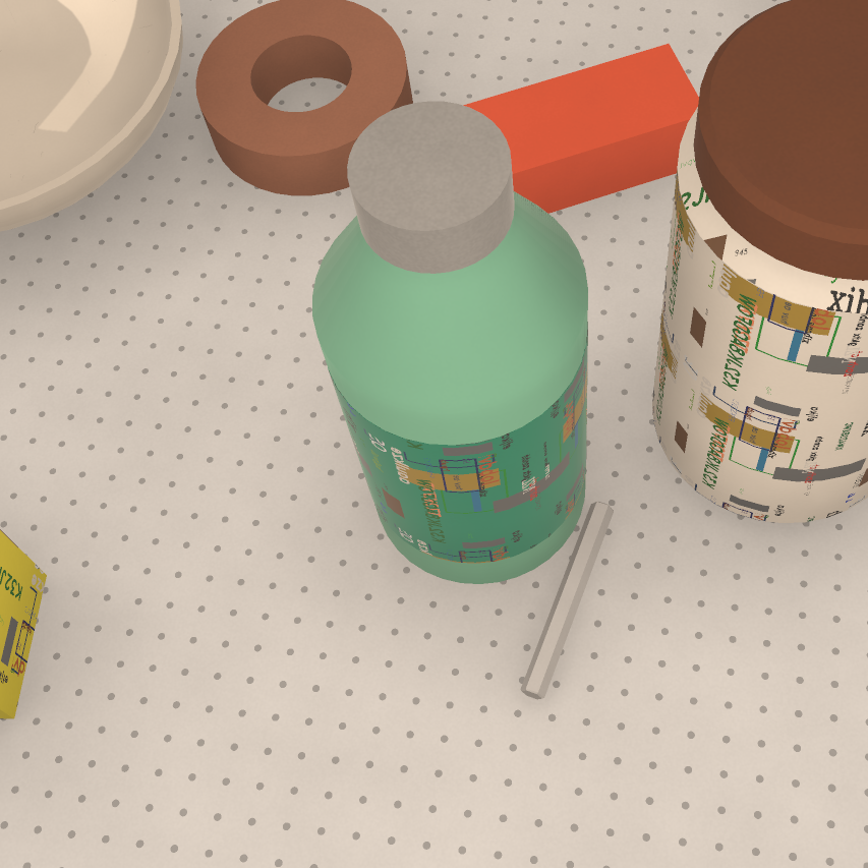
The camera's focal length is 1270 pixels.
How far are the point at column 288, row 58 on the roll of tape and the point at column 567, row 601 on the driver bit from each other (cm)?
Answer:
20.6 cm
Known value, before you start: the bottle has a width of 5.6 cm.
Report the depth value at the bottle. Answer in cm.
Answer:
24.9 cm
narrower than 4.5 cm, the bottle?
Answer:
no
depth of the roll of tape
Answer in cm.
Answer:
41.5 cm
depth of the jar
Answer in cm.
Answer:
23.6 cm
